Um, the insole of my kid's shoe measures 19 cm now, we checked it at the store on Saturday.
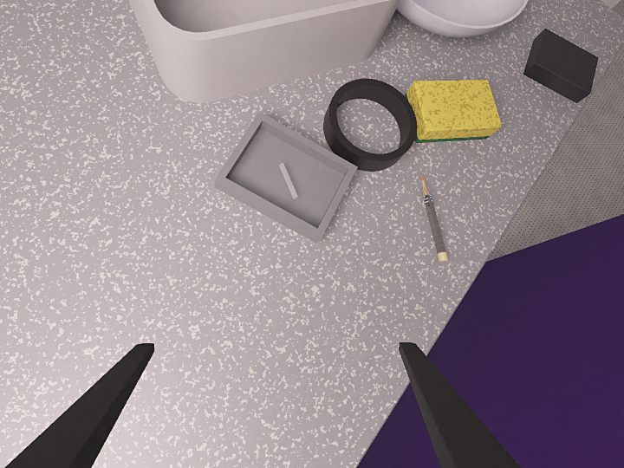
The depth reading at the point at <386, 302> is 38.4 cm.
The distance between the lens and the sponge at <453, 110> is 42.7 cm.
